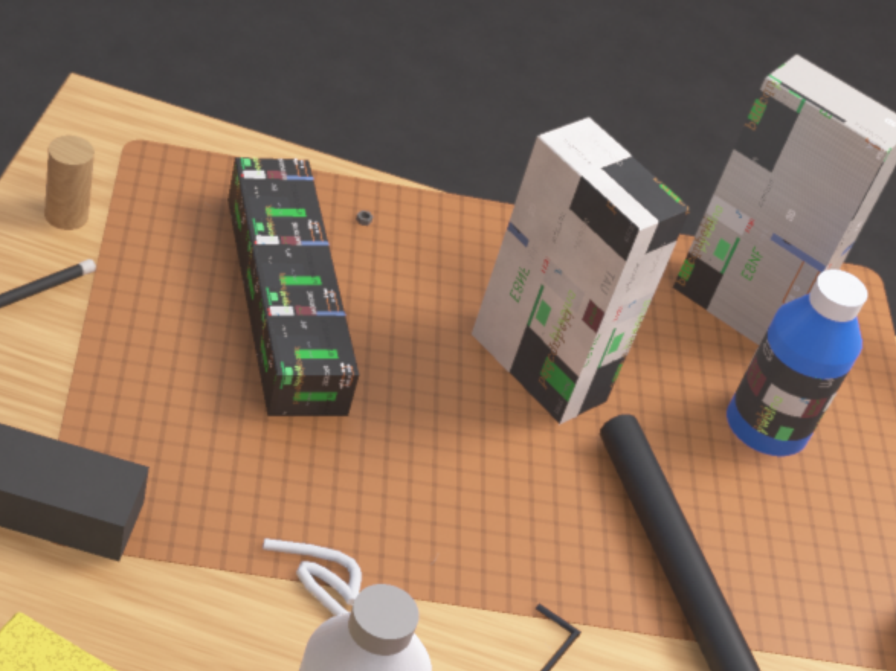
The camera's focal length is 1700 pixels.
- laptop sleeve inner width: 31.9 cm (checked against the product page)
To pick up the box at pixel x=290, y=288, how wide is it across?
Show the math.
Depth ≈ 104.7 cm
Edge pixels: (246, 294), (336, 278)
Size in the image = sqrt((336 - 246)^2 + (294 - 278)^2) = 91 px
Real size = depth * size in the image / focal length = 104.7 * 91 / 1700 = 5.6 cm
